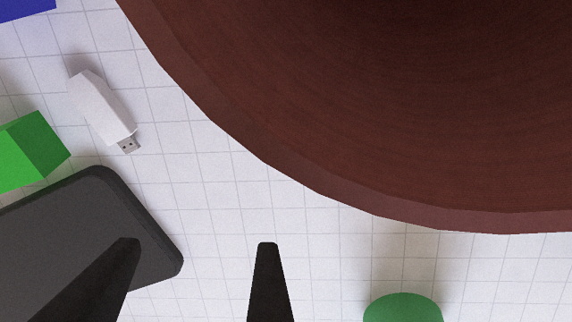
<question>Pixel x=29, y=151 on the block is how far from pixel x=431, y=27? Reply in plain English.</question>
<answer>Close to 15.5 cm.</answer>
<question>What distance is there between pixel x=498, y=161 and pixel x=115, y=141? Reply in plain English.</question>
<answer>About 15.2 cm apart.</answer>
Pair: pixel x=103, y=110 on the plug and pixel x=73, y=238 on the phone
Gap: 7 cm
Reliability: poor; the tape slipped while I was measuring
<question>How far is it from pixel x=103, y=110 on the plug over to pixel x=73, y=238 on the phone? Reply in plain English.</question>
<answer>~7.5 cm</answer>
